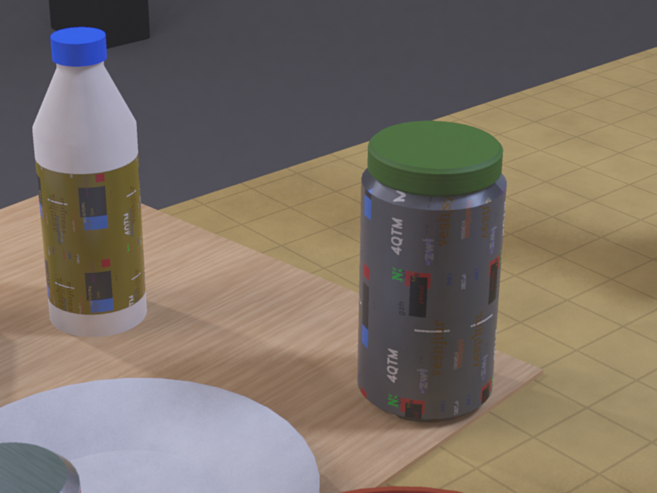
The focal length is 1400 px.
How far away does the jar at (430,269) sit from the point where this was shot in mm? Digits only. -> 699
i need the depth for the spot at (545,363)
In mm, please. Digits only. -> 807
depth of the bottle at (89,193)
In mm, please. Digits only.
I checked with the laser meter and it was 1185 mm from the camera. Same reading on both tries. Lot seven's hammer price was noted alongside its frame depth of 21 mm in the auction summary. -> 1185
